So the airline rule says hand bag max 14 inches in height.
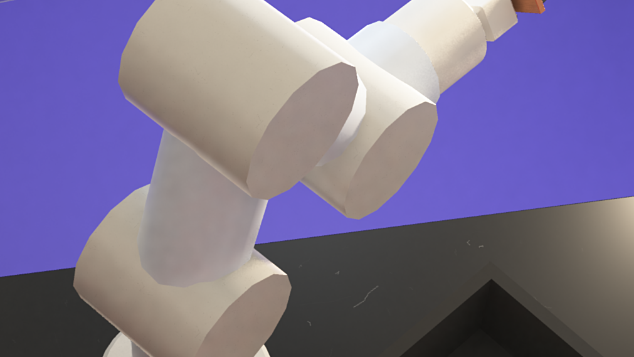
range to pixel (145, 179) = 88.1 inches
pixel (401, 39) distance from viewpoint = 49.9 inches
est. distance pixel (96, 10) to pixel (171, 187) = 51.7 inches
